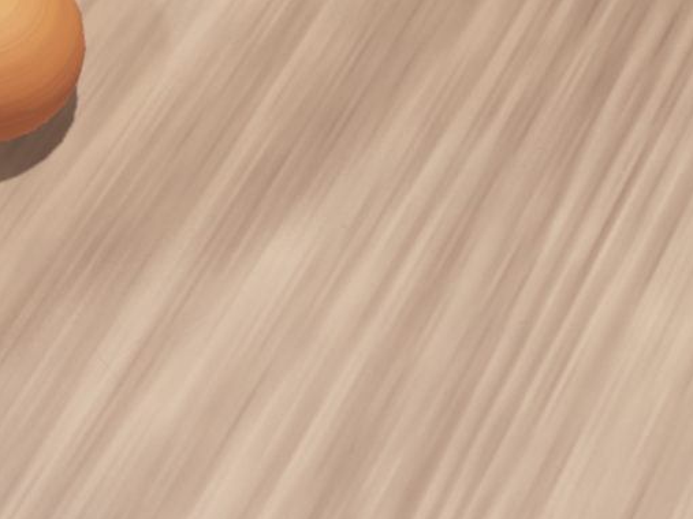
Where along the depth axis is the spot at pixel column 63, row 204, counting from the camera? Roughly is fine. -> 66 centimeters.
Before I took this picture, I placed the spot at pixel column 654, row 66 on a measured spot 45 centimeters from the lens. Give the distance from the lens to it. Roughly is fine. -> 45 centimeters.
